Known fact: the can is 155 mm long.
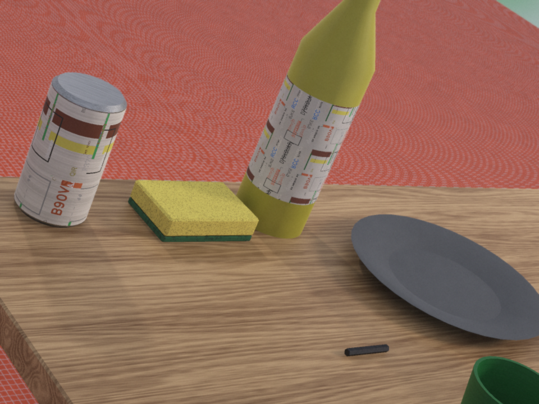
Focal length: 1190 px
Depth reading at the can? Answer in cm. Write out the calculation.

Actual size ≈ 15.5 cm (from the question)
Endpoints: (45, 224), (94, 77)
Apparent size = √((94 - 45)² + (224 - 77)²) = 155 px
Distance from the camera = focal length × actual size / apparent size = 1190 × 15.5 / 155 = 119.0 cm
